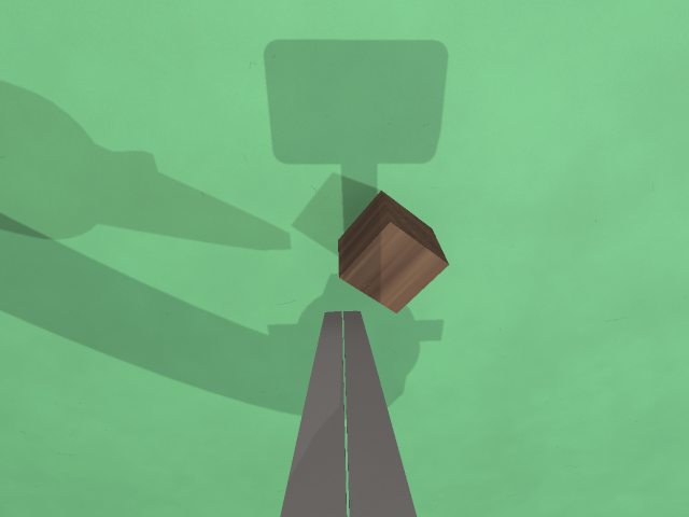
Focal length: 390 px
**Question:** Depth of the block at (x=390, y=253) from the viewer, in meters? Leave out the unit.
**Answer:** 0.156

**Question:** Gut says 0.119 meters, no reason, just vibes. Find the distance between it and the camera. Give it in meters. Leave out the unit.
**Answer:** 0.156

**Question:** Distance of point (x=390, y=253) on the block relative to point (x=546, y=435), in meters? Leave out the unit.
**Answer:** 0.213

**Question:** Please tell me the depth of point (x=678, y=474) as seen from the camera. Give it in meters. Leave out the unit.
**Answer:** 0.305

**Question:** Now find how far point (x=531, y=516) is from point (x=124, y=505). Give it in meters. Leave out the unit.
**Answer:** 0.335

